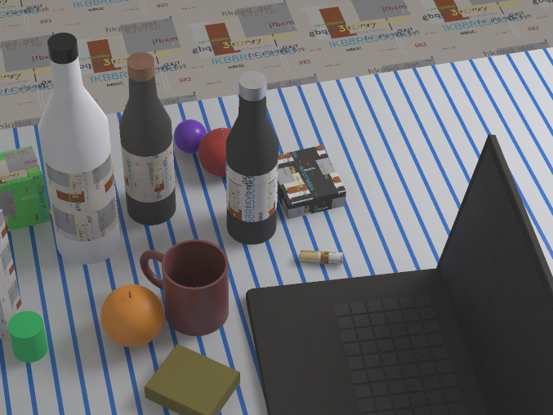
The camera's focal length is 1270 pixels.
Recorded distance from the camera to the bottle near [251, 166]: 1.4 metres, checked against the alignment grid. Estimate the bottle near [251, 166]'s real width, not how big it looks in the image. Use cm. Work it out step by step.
Depth ≈ 140.0 cm (given)
Opposite edges: (226, 158), (278, 158)
Size in the image = 278 - 226 = 52 px
Physical size = depth × size in the image / focal length = 140.0 × 52 / 1270 = 5.7 cm
